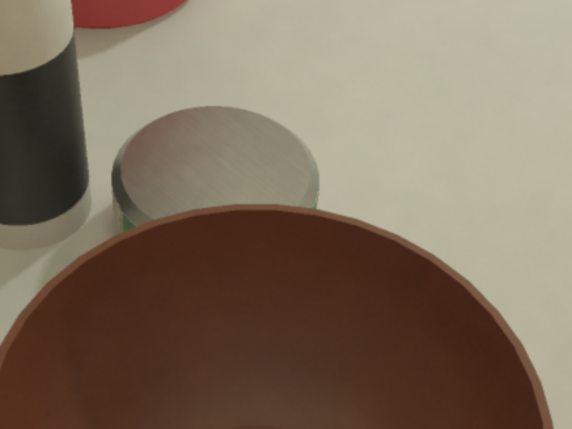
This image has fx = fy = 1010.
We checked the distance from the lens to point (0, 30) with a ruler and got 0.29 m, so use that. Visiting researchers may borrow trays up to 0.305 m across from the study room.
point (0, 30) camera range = 0.29 m
